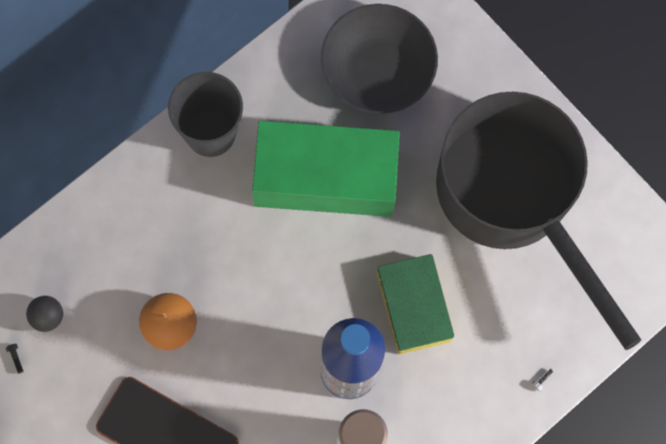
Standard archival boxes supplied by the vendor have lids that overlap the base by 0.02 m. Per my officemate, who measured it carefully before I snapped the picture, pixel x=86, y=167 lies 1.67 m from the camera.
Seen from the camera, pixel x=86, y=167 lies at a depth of 1.67 m.
